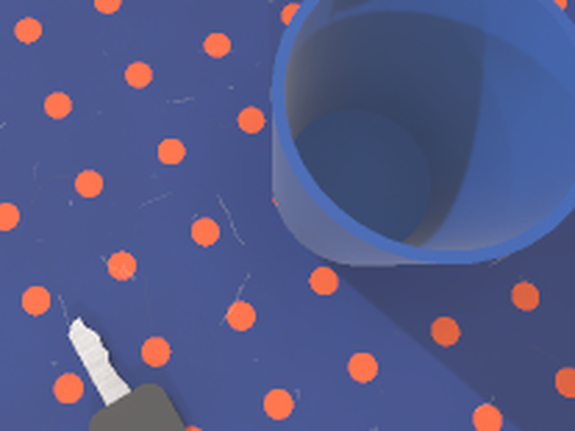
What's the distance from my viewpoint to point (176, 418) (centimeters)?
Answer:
26.7
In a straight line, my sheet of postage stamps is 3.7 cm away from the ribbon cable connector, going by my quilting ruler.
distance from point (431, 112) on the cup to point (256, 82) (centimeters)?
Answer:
6
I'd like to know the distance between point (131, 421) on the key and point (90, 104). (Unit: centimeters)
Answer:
10.4
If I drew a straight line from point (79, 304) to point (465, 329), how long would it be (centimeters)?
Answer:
12.4
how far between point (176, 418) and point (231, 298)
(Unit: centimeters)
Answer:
4.1
